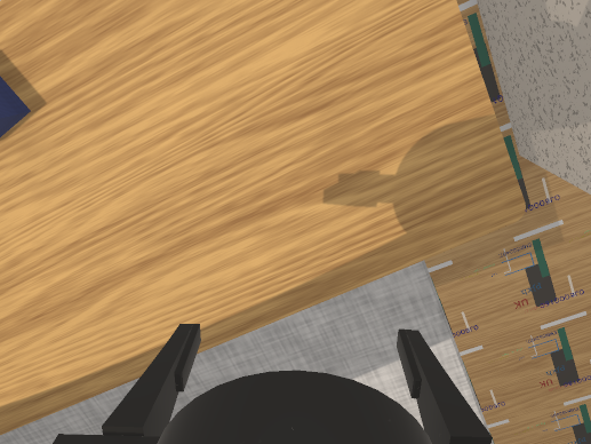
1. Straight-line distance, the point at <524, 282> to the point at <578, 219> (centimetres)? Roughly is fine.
~20 centimeters
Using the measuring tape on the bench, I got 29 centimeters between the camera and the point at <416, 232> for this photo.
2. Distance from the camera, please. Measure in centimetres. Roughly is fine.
29 centimeters
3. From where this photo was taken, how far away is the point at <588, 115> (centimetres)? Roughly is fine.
~71 centimeters
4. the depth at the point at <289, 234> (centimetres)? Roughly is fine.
~29 centimeters
